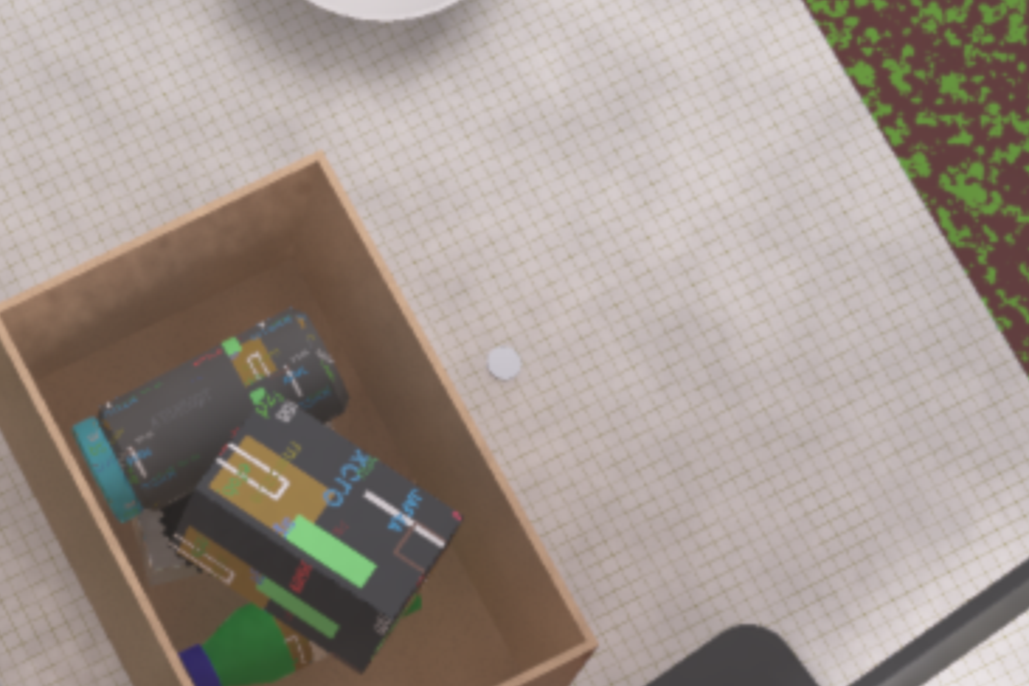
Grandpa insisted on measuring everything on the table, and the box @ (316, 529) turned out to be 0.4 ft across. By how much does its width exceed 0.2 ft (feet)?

0.2 ft.

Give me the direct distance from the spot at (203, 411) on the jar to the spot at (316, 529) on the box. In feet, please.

Approximately 0.4 ft.

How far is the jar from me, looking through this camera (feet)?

Approximately 6.7 ft.

